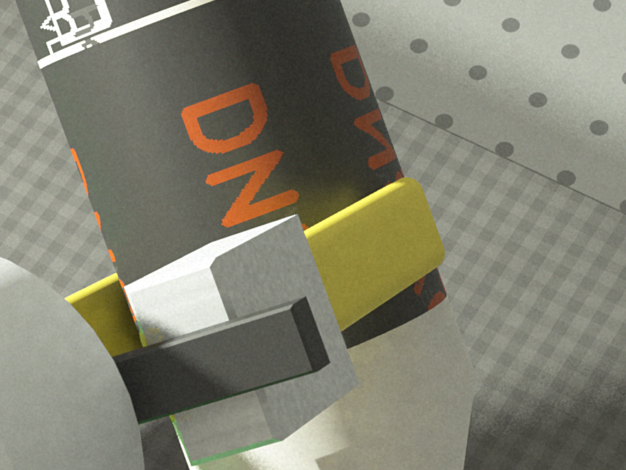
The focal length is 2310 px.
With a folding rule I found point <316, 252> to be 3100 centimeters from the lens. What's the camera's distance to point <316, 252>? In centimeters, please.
That 3100 centimeters doesn't fit this picture. I'd estimate 40.8 centimeters.
